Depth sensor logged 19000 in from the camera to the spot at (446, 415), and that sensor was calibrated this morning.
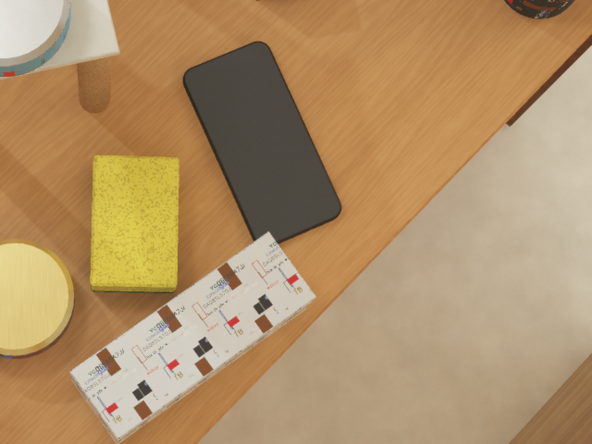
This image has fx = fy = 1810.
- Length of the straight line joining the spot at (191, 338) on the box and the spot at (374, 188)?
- Around 8.1 in.
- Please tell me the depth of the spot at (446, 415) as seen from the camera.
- I think there's been a mix-up: it looks like 87.1 in, not 19000 in.
